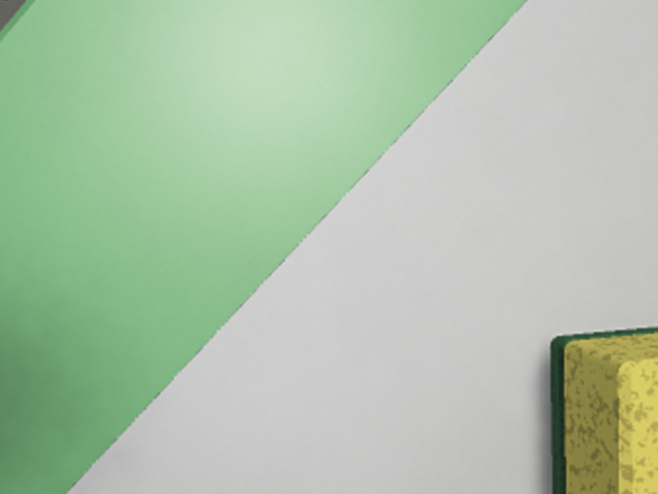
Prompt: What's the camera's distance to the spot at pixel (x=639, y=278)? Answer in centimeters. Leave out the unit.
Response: 22.4

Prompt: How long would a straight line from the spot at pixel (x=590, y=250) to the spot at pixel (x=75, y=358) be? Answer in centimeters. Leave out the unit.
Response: 13.9

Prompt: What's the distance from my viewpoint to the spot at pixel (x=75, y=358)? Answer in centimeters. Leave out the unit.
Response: 19

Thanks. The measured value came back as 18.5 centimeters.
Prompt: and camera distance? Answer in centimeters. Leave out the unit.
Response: 18.5

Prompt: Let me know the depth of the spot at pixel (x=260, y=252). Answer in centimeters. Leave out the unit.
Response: 19.4

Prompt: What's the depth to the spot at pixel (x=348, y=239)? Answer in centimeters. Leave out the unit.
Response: 19.8

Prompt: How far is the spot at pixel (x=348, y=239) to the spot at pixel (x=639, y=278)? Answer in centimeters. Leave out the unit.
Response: 8.1

